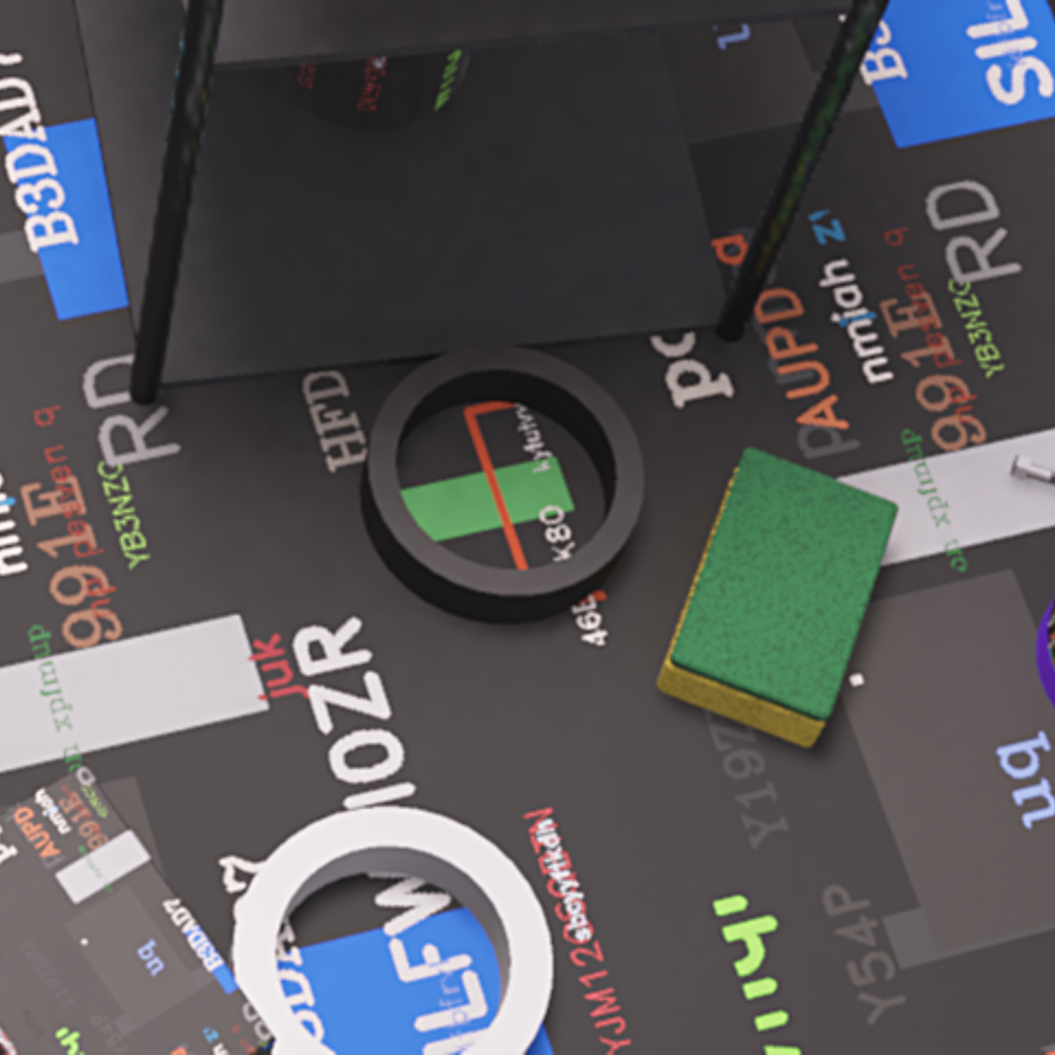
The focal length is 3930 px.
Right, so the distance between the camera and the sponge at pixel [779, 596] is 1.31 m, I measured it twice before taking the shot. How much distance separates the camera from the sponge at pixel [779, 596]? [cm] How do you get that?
Distance from the camera = 131.0 cm (from the question)
So the depth is 131.0 cm.
